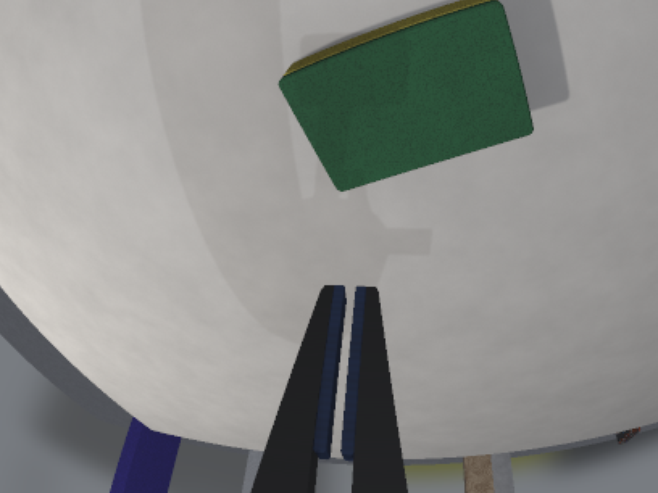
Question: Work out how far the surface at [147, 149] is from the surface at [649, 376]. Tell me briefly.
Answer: approx 63.1cm

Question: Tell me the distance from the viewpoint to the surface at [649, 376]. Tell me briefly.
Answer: The surface at [649, 376] sits about 41cm away.

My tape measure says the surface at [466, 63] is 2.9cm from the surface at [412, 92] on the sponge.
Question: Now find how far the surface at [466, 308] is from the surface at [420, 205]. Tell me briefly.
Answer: It comes to 12.1cm.

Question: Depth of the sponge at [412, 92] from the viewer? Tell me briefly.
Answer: Depth: 17.2cm.

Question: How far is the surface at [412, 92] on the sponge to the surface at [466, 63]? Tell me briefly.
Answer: You said it's 2.9cm.

